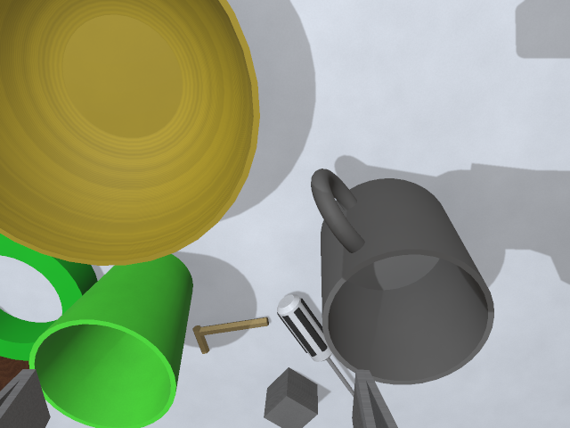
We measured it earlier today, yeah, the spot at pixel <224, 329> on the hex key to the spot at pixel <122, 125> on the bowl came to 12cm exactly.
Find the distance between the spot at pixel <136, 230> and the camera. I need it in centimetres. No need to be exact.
20
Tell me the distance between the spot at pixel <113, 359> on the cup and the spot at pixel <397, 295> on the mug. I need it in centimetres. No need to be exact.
14
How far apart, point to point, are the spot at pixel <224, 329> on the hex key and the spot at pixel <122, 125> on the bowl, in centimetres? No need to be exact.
12
